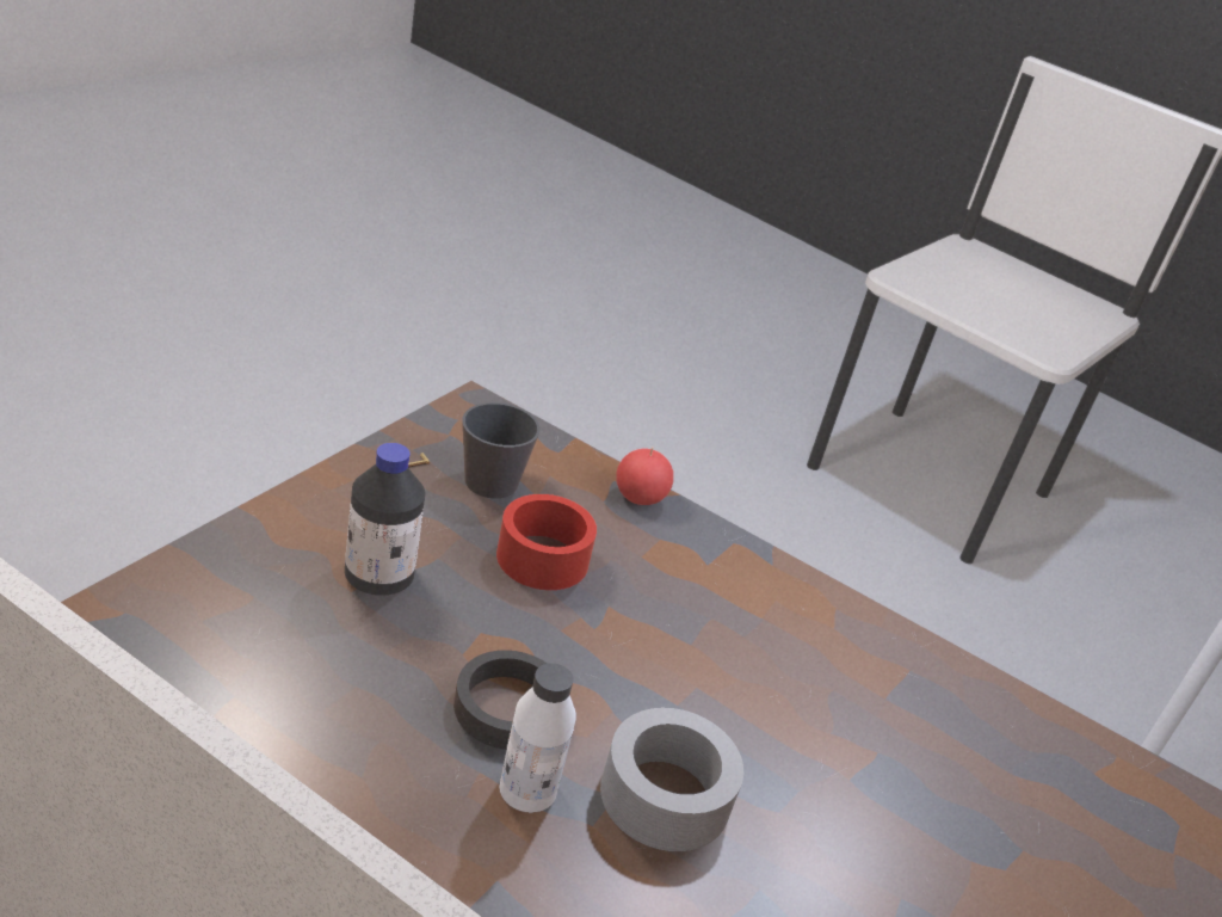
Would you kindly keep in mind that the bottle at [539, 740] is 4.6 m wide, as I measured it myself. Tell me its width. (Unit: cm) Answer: That 4.6 m doesn't fit this picture. I'd estimate 4.6 cm.
